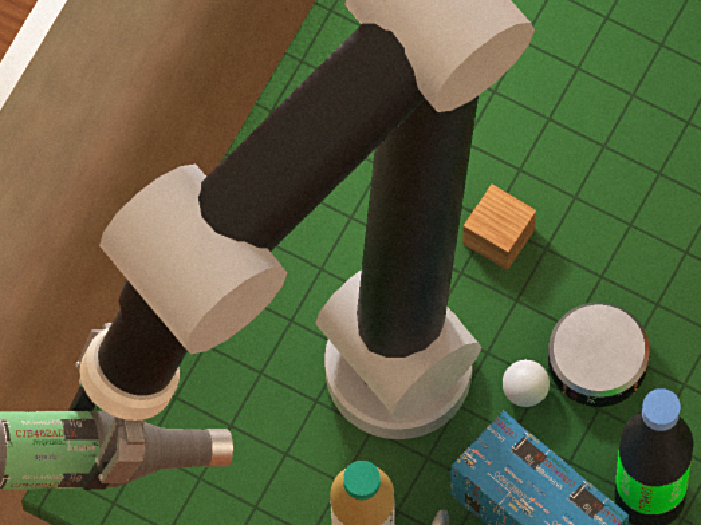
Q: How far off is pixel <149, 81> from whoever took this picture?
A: 4.88 meters
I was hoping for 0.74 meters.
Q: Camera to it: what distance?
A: 4.88 meters
